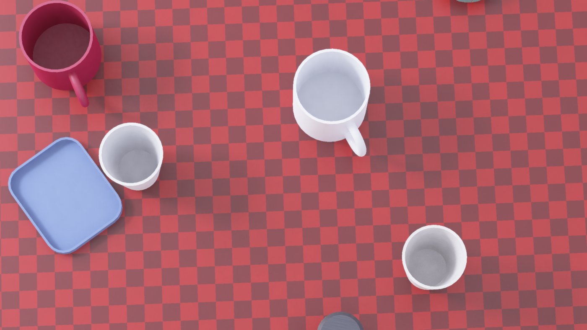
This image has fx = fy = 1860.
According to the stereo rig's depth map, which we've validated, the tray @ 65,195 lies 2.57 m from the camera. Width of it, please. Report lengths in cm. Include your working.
Depth ≈ 257.0 cm (as stated)
Edges: (30, 220), (100, 170)
Size in the image = √((100 − 30)² + (220 − 170)²) = 86 px
Physical size = depth × size in the image ÷ focal length = 257.0 × 86 ÷ 1860 = 11.9 cm
